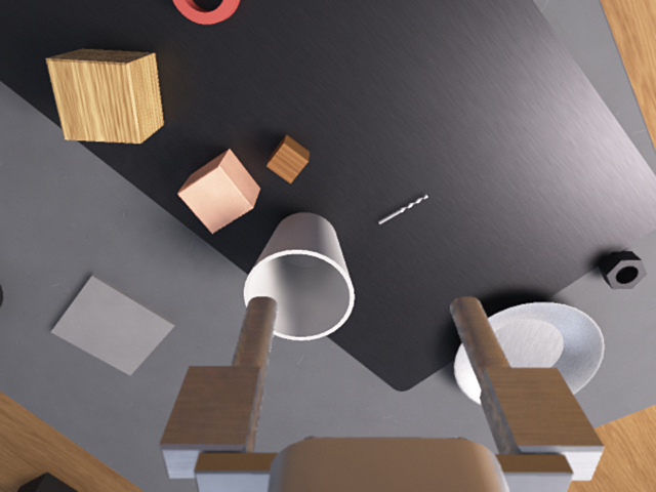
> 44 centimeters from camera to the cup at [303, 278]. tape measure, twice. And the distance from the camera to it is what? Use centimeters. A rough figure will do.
44 centimeters.
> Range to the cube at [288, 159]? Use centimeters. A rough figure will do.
38 centimeters.
